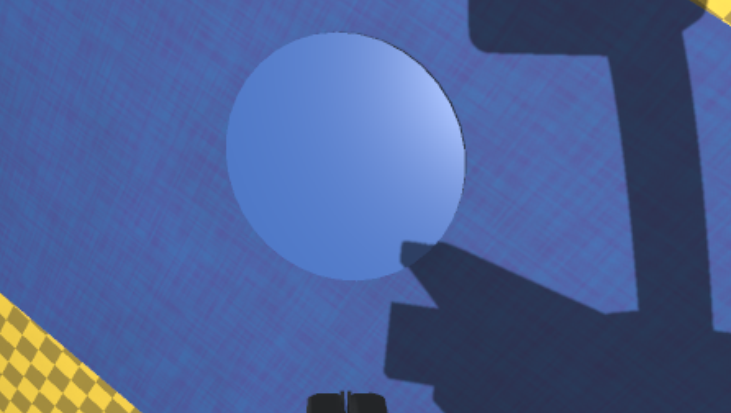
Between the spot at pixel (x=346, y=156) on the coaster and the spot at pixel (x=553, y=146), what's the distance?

about 7.3 centimetres

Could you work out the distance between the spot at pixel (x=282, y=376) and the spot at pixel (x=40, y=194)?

about 14.9 centimetres

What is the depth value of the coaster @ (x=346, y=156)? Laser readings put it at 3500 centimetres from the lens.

About 21.5 centimetres, going by the photo. Is 3500 centimetres a typo?

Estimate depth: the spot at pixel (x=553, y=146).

about 19.7 centimetres

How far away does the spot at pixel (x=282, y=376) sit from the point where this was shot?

about 25.8 centimetres

